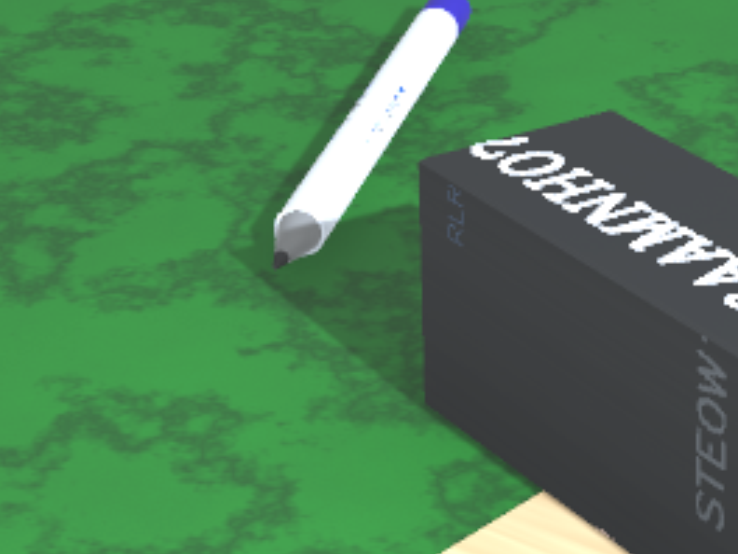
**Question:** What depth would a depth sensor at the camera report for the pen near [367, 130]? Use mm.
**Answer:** Estimated at 611 millimetres.

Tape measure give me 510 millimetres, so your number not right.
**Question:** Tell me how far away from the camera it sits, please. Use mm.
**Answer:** The answer is 510 millimetres.

